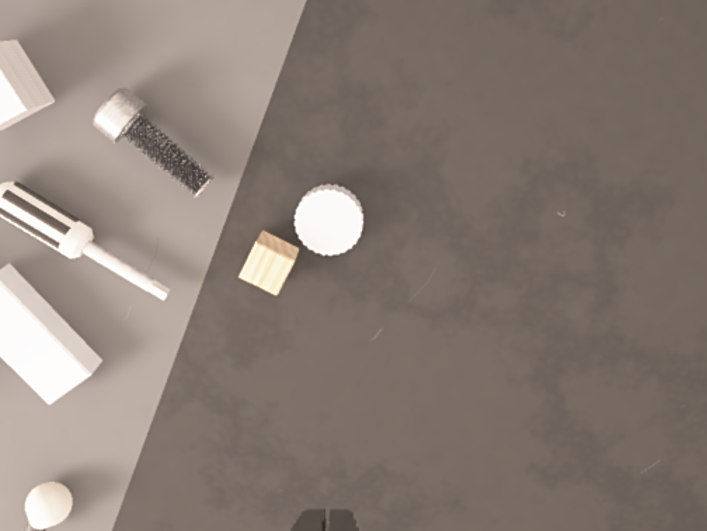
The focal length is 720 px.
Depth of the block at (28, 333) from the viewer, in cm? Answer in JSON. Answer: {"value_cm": 40.2}
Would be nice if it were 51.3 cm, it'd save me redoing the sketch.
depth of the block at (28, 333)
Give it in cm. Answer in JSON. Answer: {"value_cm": 40.2}
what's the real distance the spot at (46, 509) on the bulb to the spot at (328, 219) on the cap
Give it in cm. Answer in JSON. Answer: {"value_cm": 24.7}
